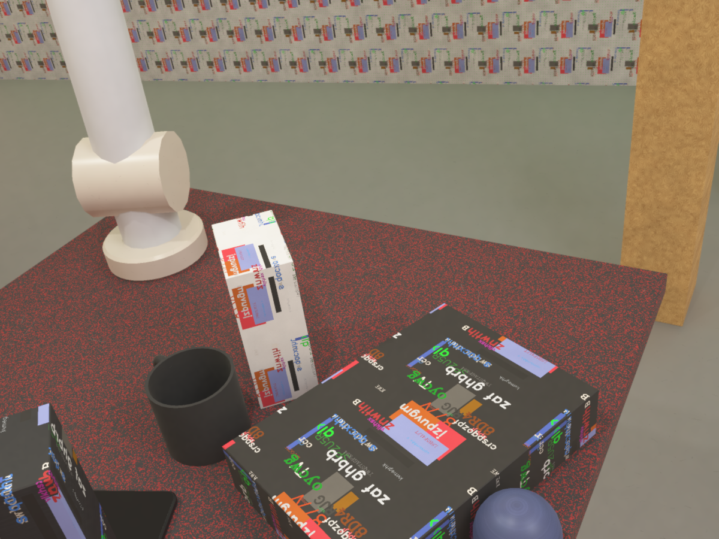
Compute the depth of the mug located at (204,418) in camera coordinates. about 67.7 cm
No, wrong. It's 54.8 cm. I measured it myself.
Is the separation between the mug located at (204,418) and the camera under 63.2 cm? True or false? true
